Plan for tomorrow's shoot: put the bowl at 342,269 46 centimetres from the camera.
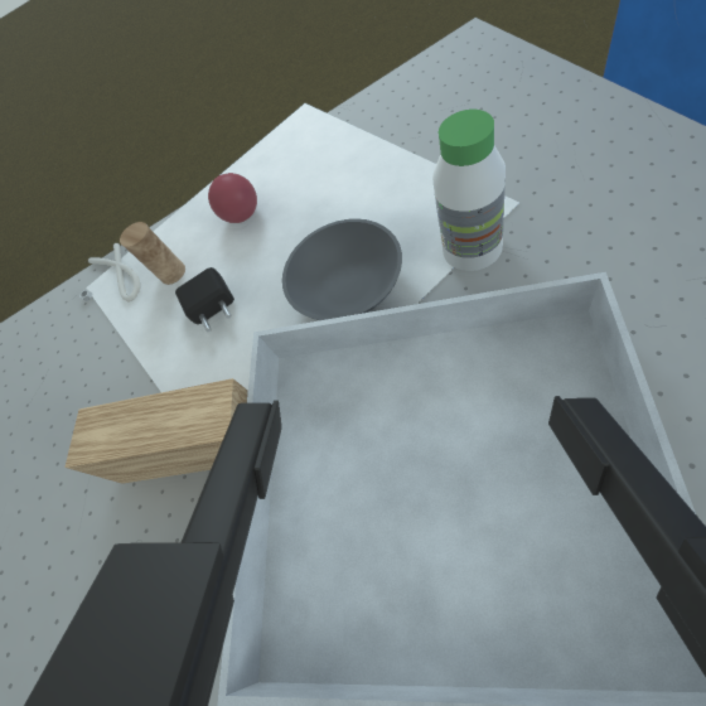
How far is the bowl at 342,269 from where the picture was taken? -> 35 centimetres
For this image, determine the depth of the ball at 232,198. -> 38 centimetres
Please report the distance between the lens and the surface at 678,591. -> 9 centimetres
